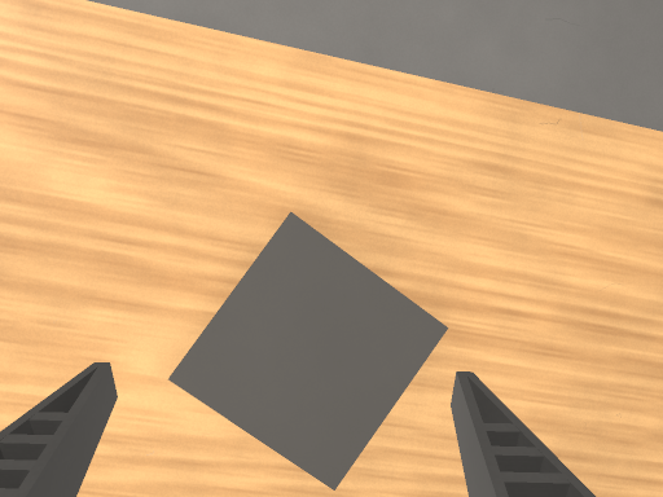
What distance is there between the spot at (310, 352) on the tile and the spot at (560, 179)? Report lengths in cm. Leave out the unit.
12.9
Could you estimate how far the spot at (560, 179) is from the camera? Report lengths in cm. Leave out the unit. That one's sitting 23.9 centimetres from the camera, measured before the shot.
23.9
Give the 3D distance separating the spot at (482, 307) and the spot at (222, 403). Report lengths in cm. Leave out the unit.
11.3
